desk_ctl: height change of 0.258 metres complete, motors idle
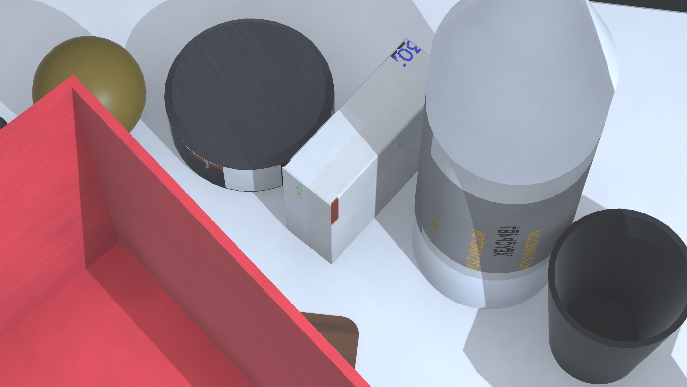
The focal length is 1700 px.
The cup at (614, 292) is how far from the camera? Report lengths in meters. 0.827 metres
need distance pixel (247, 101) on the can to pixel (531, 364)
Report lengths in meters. 0.19 metres
